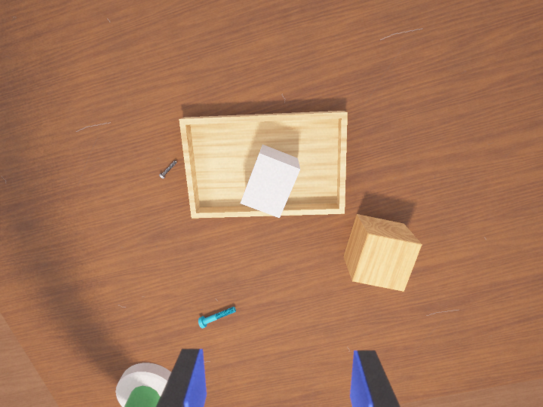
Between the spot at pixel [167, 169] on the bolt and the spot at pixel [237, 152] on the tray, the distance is 8.6 centimeters.
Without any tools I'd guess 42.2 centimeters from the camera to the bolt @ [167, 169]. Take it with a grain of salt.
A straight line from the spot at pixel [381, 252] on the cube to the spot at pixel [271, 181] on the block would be 14.5 centimeters long.
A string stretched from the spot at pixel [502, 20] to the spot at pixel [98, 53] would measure 42.8 centimeters.
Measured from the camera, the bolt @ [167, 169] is 41.2 centimeters away.
